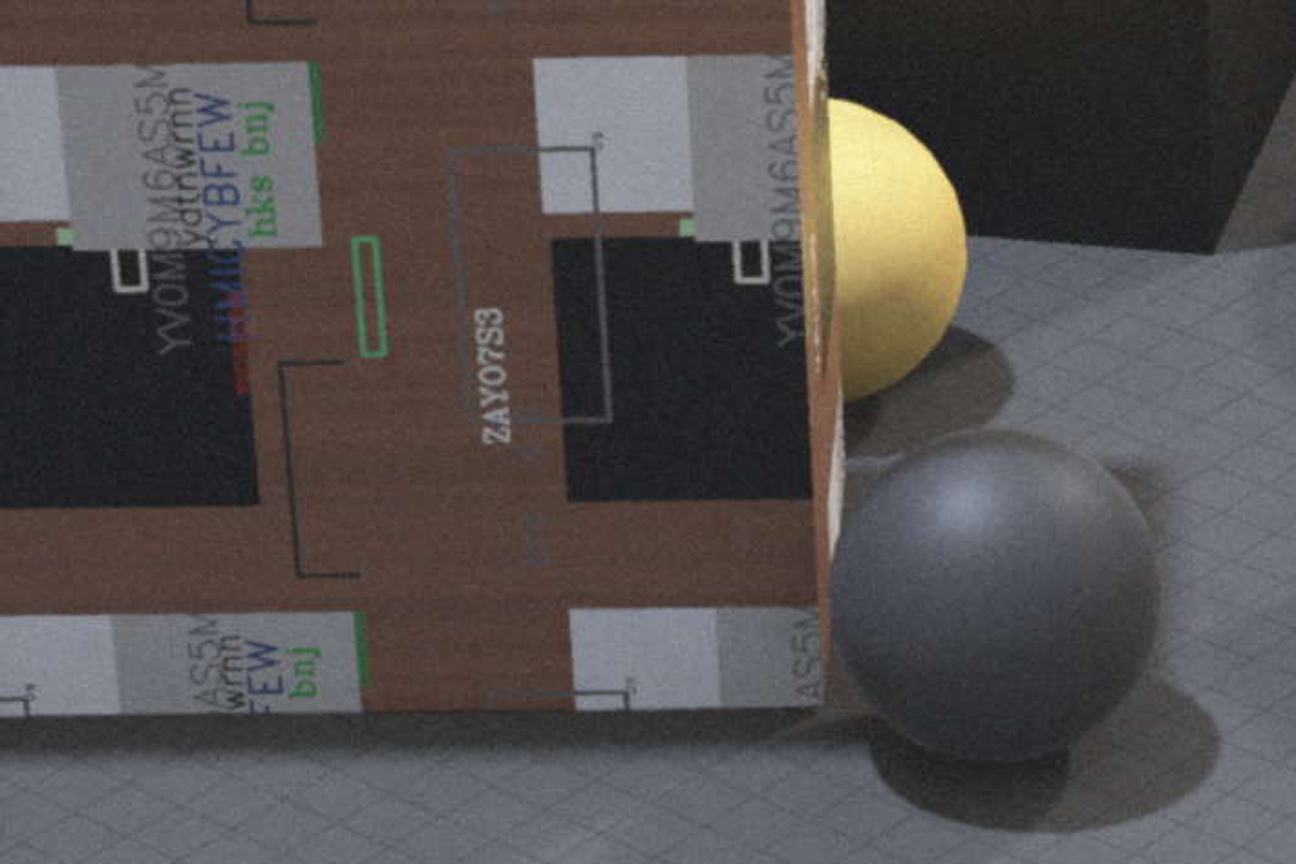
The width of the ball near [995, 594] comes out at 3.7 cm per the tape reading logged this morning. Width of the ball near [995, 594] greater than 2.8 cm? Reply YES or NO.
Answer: YES
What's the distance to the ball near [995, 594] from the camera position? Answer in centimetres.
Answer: About 79.6 cm
